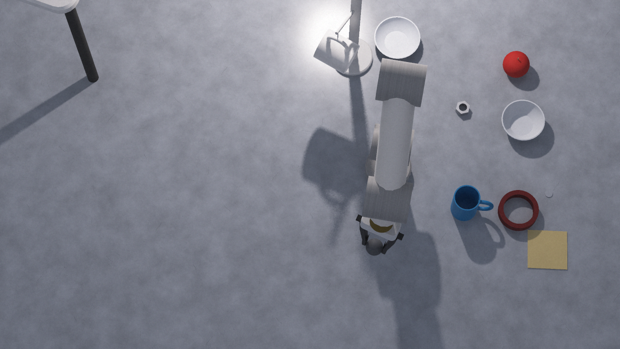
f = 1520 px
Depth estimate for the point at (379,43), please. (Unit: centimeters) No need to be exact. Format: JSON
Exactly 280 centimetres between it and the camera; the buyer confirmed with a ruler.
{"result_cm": 280}
